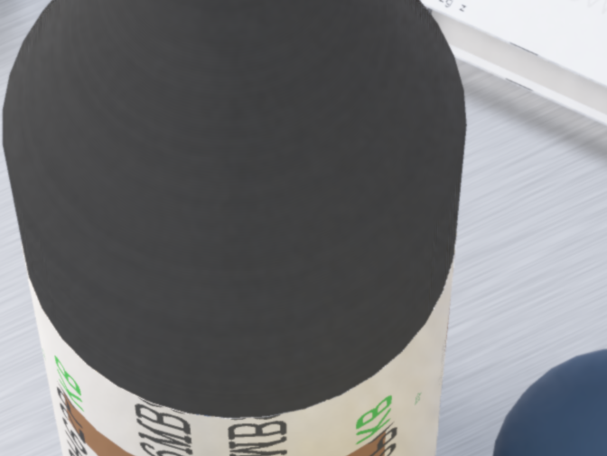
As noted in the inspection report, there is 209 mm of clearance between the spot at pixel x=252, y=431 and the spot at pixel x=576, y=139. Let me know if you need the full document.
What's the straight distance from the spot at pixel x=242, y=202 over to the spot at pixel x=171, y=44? 30 mm
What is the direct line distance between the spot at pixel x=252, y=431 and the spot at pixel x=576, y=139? 209 mm
